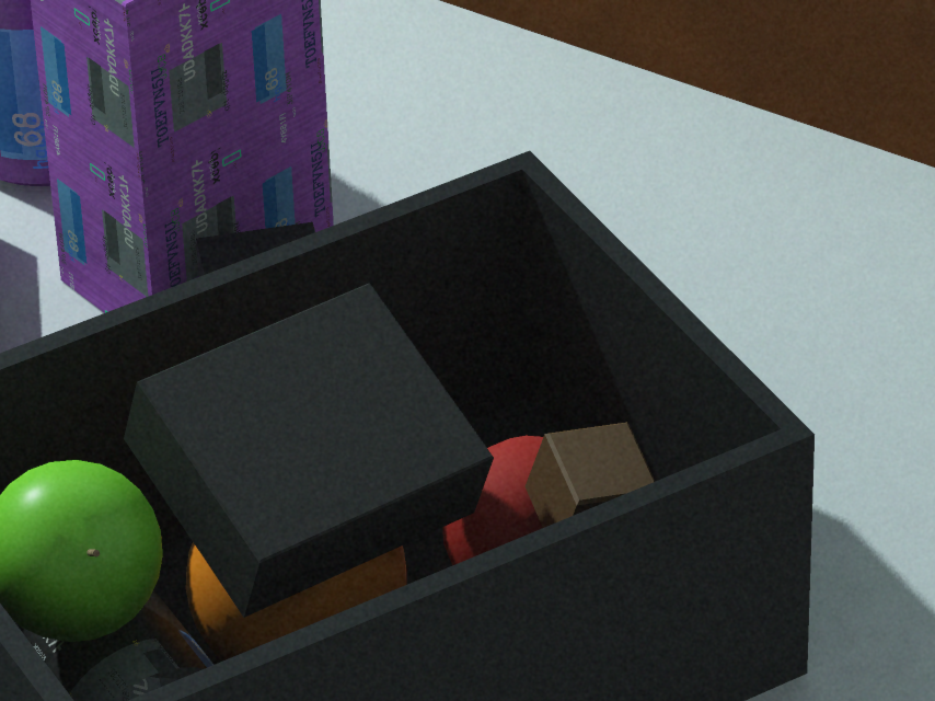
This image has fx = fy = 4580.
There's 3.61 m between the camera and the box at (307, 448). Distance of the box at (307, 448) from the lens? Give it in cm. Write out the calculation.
Distance ≈ 361.0 cm (as stated)
Answer: 361.0 cm
